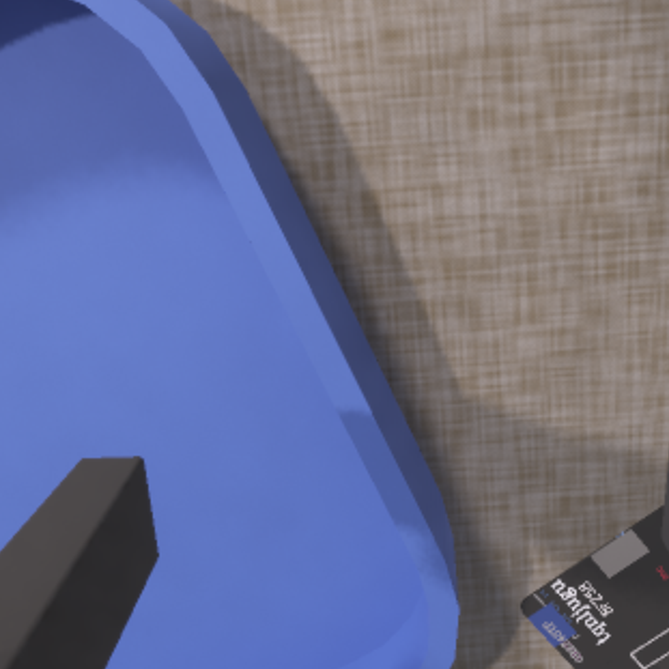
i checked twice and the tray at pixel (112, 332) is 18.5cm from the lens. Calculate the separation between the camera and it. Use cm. 18.5
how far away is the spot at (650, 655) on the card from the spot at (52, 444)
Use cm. 16.5
